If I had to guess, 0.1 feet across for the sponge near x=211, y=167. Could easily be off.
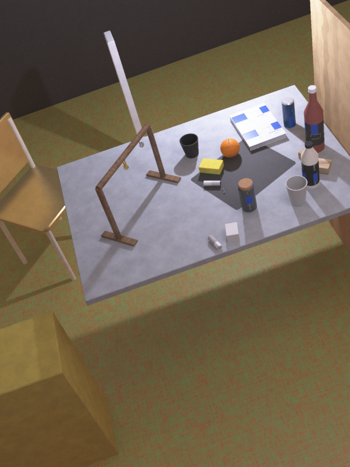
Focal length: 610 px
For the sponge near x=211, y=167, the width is 0.2 feet.
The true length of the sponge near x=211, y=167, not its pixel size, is 0.3 feet.
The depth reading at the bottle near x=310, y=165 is 7.6 feet.
